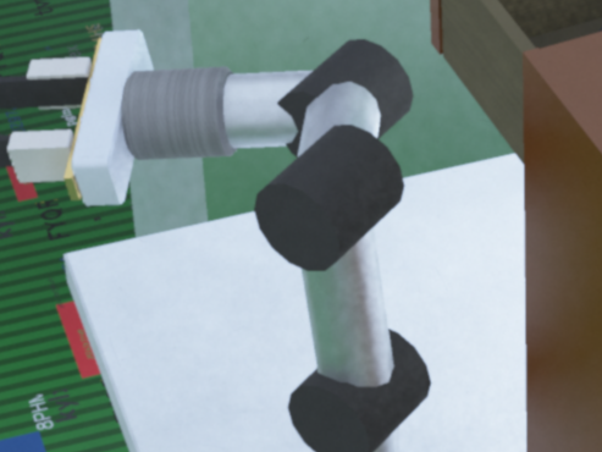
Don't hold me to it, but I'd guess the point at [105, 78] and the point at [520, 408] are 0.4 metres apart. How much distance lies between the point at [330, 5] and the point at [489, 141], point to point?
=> 0.24 metres
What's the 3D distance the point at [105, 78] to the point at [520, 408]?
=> 0.38 metres
